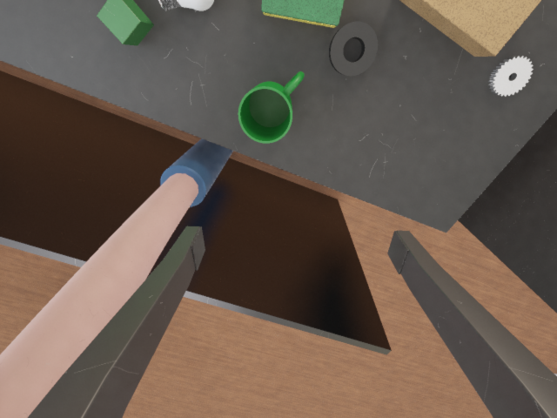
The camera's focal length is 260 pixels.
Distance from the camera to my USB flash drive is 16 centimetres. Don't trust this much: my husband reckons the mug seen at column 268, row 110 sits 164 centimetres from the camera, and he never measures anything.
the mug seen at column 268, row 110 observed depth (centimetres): 45
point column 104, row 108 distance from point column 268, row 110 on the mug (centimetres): 102
